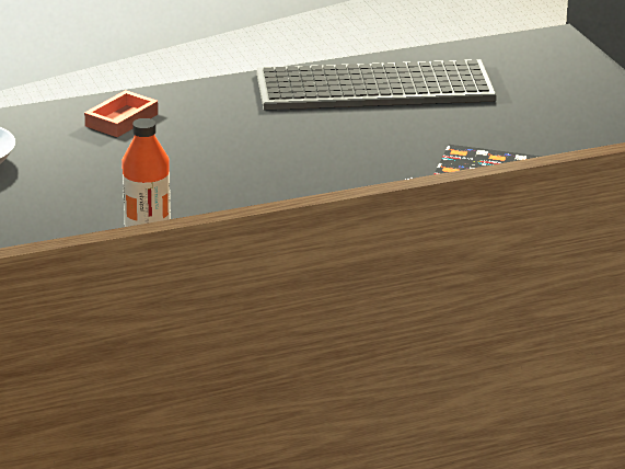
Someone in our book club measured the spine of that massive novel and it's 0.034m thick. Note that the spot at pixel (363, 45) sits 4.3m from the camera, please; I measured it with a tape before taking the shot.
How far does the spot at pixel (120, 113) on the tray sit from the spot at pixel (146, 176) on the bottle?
From the spot at pixel (146, 176) on the bottle to the spot at pixel (120, 113) on the tray it is 0.3m.

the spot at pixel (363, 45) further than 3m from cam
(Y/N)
Y

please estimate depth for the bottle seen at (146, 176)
The depth of the bottle seen at (146, 176) is 2.1m.

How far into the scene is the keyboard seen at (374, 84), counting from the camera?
The z-distance from the camera to the keyboard seen at (374, 84) is 2.5m.

